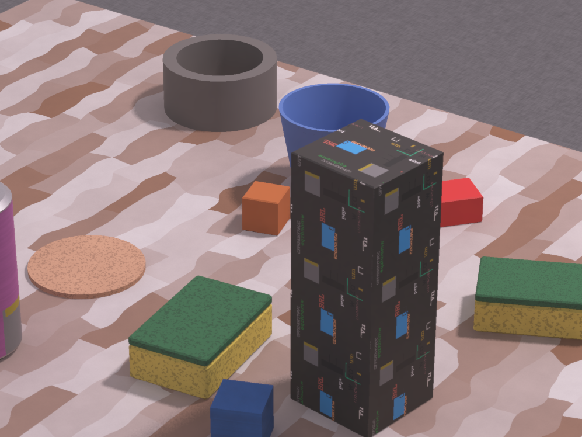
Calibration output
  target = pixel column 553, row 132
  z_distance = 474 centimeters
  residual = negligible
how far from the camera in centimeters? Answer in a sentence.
The z-distance from the camera to pixel column 553, row 132 is 474 centimeters.
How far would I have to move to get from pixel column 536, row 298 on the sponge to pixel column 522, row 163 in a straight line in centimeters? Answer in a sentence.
Taking depth into account, pixel column 536, row 298 on the sponge and pixel column 522, row 163 are 38 centimeters apart.
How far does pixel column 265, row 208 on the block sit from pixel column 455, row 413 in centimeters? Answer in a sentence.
The 3D distance between pixel column 265, row 208 on the block and pixel column 455, row 413 comes to 39 centimeters.
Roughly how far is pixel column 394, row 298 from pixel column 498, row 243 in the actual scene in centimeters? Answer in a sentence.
The direct distance between pixel column 394, row 298 and pixel column 498, row 243 works out to 39 centimeters.
